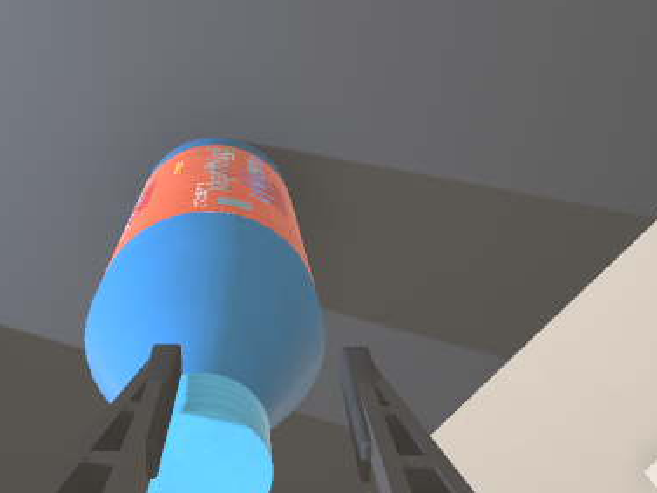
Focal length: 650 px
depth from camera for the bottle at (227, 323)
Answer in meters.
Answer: around 0.15 m
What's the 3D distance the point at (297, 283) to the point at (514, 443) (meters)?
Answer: around 1.472 m
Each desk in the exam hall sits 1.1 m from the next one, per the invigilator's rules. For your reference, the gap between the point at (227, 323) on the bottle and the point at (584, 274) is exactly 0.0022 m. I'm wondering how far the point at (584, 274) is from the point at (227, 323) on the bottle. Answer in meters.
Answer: Roughly 0.223 m. The 0.0022 m figure must have the wrong number or unit.
